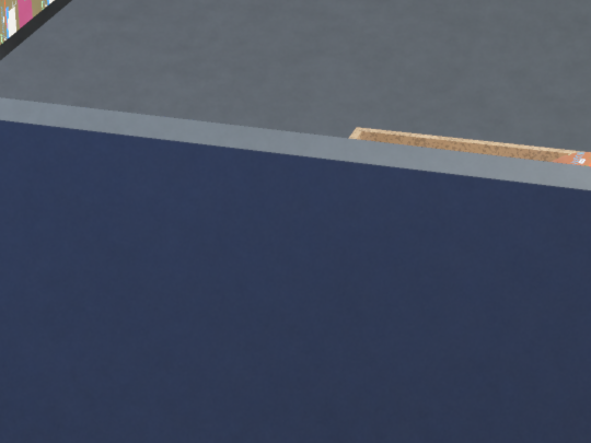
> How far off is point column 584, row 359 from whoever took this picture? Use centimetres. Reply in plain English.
102.6 cm or so.
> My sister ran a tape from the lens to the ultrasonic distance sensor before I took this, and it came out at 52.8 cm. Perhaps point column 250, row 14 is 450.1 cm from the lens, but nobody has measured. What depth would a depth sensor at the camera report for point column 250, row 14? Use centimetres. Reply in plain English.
Close to 469.3 cm.
